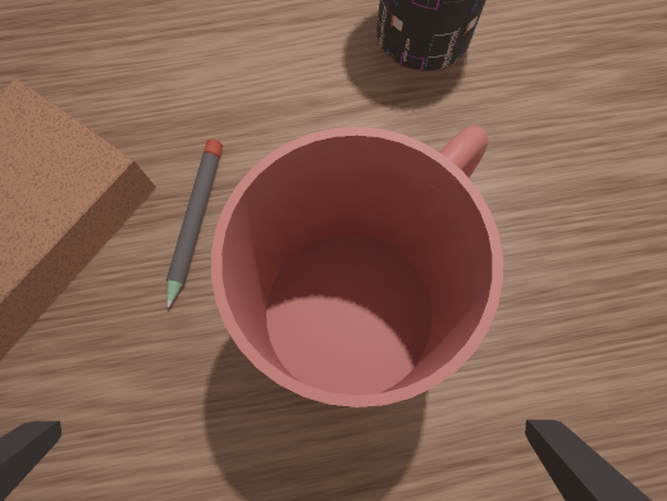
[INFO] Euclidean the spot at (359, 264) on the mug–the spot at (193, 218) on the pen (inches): 3.2
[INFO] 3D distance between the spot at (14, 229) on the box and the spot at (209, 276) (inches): 3.3
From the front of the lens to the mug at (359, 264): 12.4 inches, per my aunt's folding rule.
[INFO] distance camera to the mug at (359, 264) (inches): 12.4
